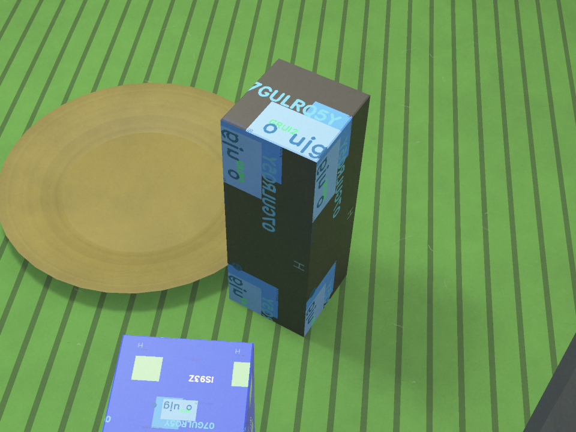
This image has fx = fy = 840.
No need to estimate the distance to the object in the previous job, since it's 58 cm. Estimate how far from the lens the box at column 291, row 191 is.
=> 53.9 cm
